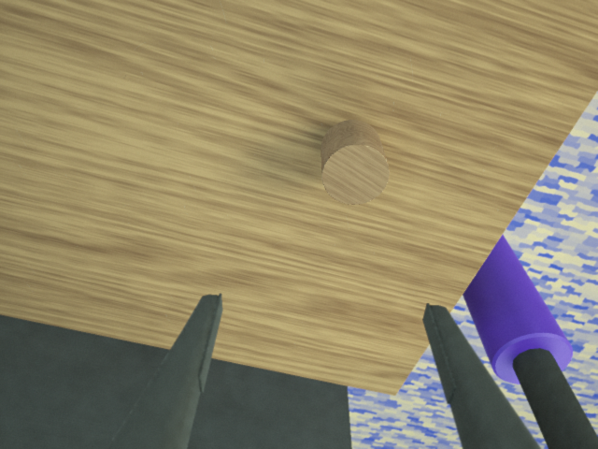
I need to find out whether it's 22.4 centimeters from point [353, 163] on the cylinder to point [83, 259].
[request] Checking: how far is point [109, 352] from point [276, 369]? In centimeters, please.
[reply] about 33.8 centimeters
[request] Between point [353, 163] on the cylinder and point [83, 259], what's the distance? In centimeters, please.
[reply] about 31.3 centimeters
